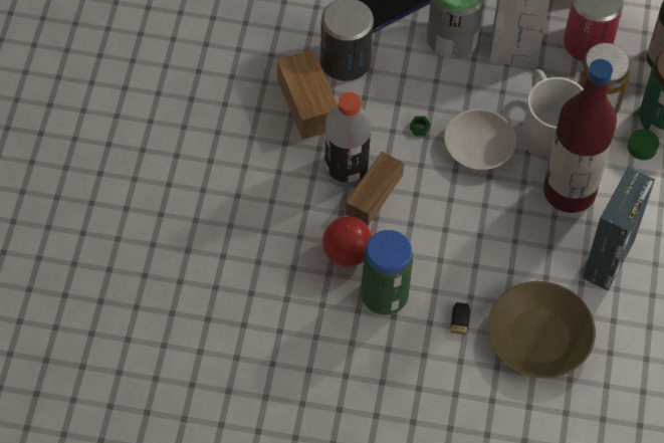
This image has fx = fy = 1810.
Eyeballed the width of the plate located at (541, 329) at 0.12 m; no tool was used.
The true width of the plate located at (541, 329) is 0.14 m.
